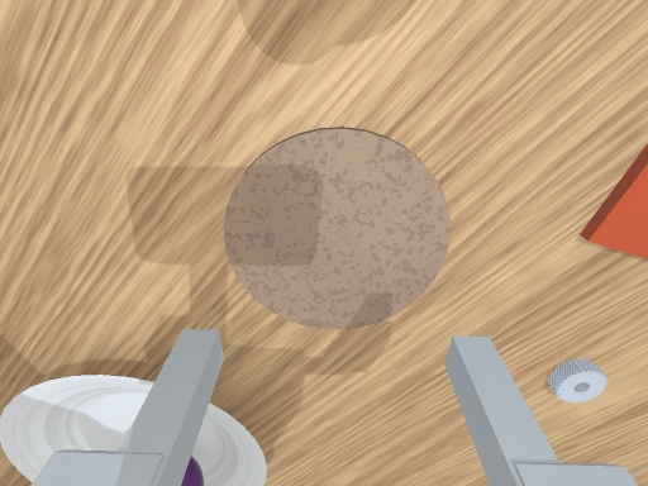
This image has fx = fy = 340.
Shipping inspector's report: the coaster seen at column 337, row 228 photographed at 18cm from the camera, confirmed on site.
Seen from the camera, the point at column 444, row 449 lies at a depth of 28cm.
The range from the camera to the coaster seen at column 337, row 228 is 18cm.
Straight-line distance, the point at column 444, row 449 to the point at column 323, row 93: 29cm.
